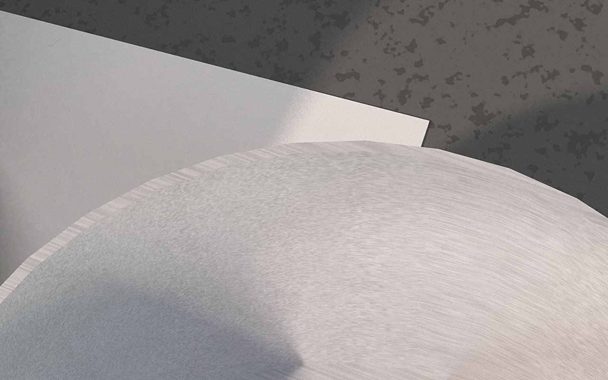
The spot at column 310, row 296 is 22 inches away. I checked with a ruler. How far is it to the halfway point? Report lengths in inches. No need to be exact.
11 inches
